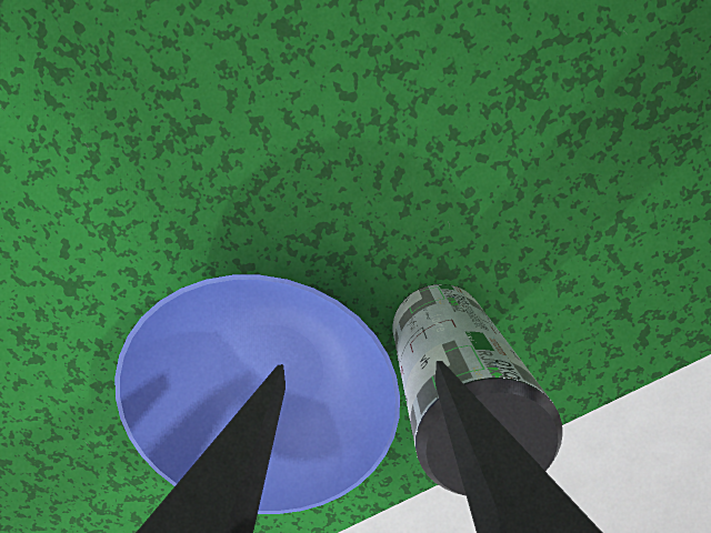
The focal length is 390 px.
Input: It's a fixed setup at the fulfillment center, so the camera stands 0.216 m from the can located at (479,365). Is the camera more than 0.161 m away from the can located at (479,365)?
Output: Yep.
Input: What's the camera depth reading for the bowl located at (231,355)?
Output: Roughly 0.361 m.
